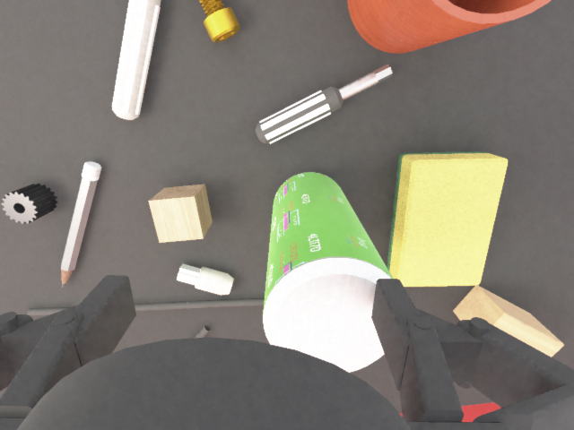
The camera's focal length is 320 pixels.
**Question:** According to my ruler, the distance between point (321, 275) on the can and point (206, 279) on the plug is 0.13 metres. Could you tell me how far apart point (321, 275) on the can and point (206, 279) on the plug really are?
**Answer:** 0.13 metres

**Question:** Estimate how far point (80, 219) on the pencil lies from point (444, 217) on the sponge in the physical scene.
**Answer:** 0.206 metres

